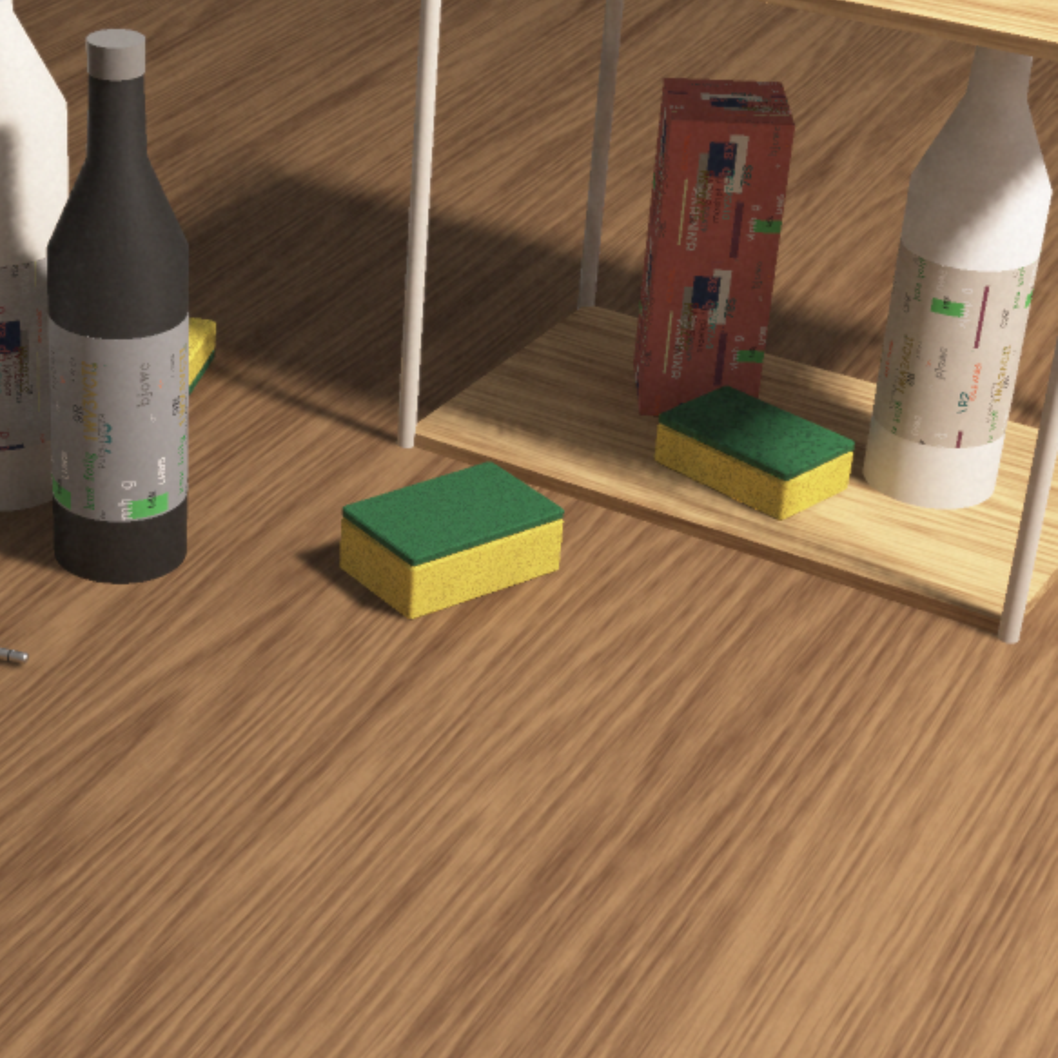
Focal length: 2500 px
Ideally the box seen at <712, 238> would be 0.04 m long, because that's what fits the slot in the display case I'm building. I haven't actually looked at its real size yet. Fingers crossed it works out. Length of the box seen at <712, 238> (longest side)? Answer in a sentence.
The overall length of the box seen at <712, 238> works out to 0.19 m.

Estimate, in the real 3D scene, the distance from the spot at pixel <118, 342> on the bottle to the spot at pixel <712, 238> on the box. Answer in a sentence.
As the crow flies, the spot at pixel <118, 342> on the bottle to the spot at pixel <712, 238> on the box is 0.4 m.

